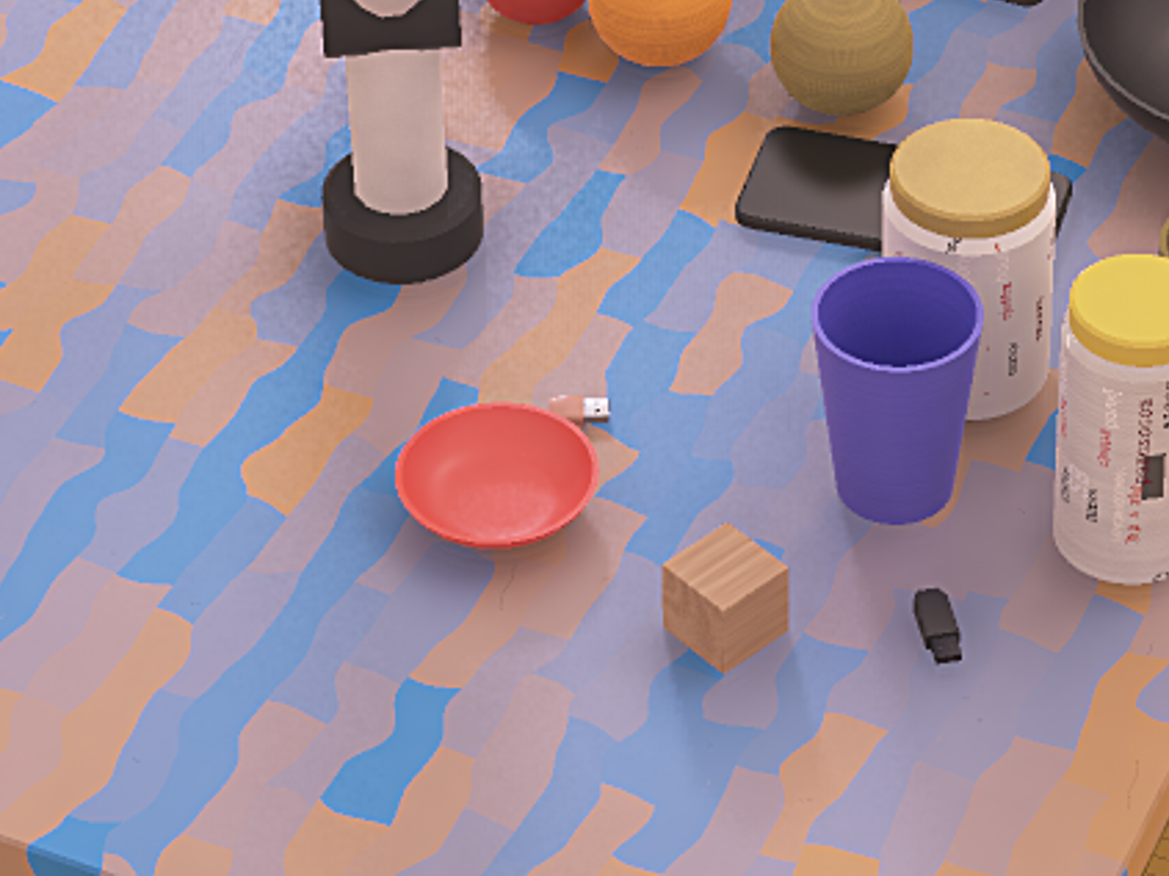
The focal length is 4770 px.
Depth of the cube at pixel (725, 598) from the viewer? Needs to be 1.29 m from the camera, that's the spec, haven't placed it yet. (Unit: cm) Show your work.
True size ≈ 5.9 cm
Edges: (672, 632), (778, 562)
Size in pixels = √((778 − 672)² + (632 − 562)²) = 127 px
Distance from the camera = focal length × true size ÷ size in pixels = 4770 × 5.9 ÷ 127 = 221.6 cm
